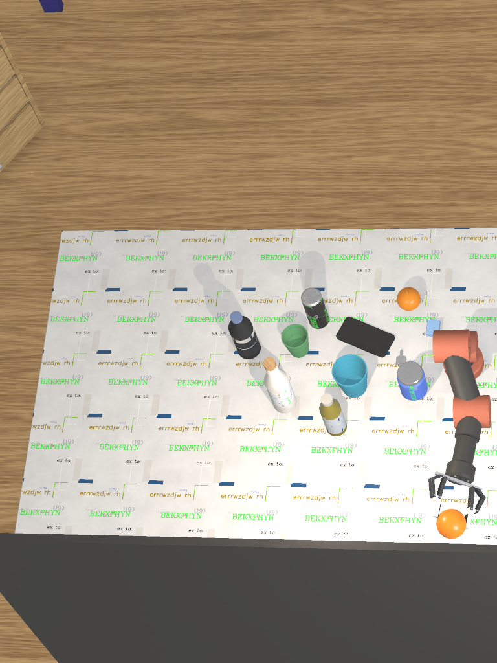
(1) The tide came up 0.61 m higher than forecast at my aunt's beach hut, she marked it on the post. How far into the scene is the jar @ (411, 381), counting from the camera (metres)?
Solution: 5.27 m.
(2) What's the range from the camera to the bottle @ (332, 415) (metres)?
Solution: 5.24 m.
